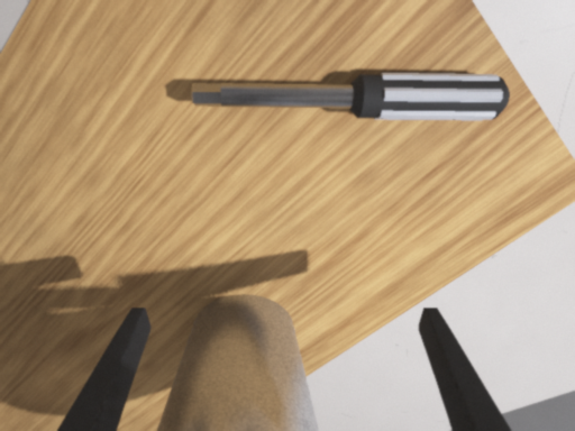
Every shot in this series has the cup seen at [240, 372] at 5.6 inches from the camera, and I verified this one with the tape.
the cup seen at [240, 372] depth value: 5.6 inches
